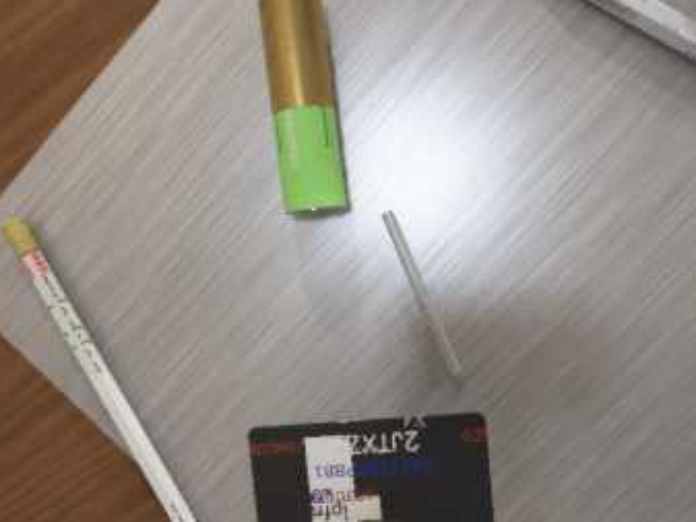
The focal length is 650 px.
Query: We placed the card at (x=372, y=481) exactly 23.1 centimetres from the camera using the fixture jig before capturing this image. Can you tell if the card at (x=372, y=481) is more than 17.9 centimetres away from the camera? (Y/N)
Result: Y
